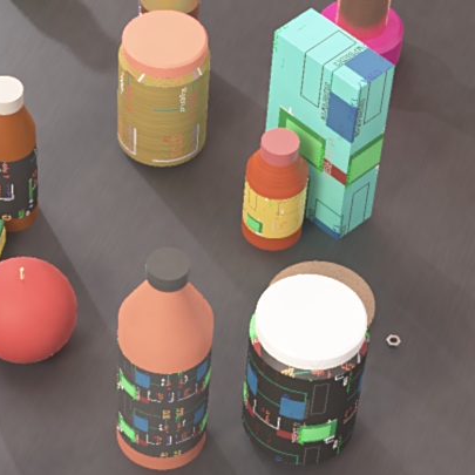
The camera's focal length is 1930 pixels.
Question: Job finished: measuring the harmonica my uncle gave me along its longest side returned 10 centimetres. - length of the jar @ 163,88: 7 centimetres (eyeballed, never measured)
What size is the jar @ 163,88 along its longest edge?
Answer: Approx. 13 centimetres

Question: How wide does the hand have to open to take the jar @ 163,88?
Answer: Approx. 7 centimetres

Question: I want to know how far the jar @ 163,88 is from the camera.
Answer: Approx. 157 centimetres

